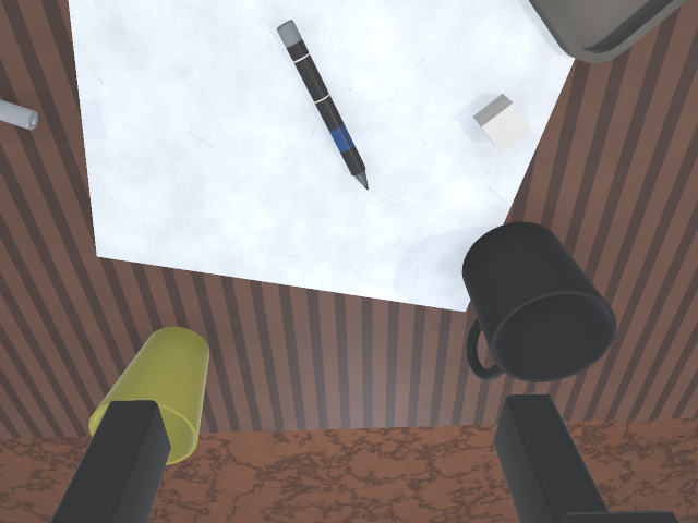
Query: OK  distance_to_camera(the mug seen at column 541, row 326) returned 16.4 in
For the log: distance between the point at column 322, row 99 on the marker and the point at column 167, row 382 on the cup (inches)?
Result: 10.5
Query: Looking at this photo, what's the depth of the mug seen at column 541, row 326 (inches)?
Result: 16.4
